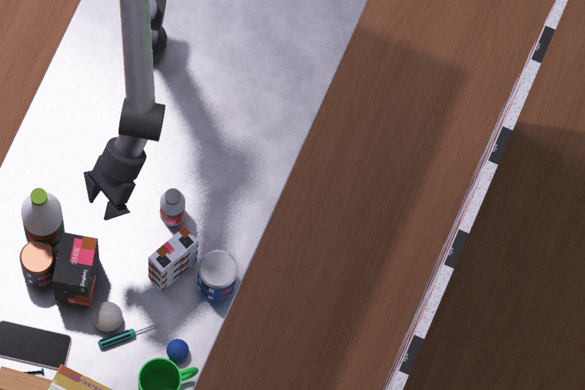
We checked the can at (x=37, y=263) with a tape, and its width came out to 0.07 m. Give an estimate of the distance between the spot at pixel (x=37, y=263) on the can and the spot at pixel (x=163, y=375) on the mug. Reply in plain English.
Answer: I get 0.36 m.
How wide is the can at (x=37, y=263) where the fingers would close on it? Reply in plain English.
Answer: 0.07 m
